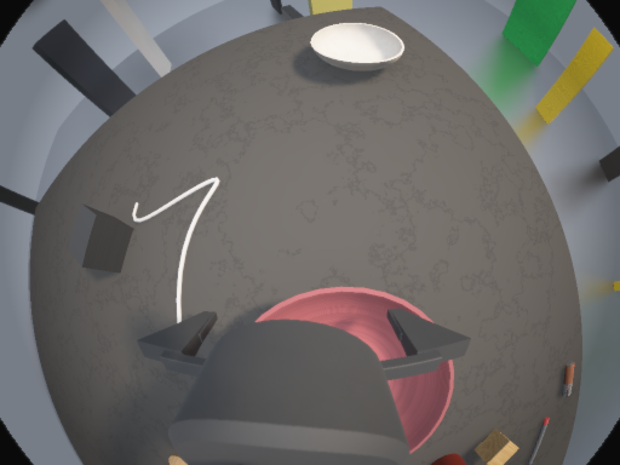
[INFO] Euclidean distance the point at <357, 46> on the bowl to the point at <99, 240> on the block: 415 mm.
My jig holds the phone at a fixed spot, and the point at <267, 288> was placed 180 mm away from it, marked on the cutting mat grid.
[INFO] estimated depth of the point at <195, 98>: 254 mm.
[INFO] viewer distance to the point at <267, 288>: 180 mm.
